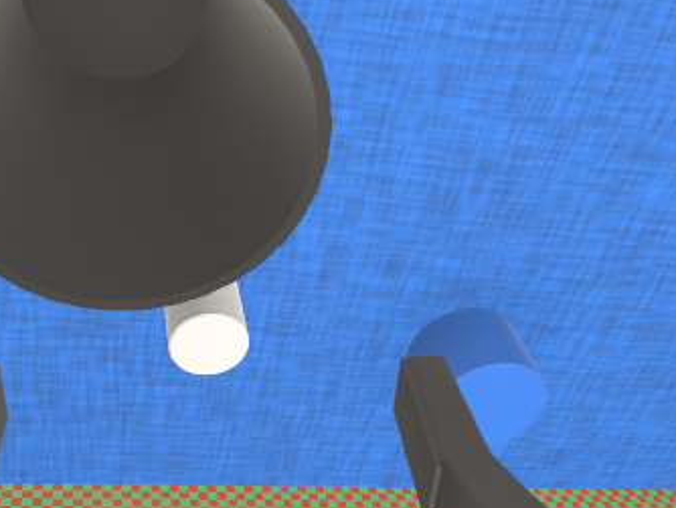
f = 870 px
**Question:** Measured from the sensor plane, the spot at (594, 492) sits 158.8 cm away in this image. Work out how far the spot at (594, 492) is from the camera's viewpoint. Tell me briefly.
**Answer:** Using the given value, 158.8 cm.

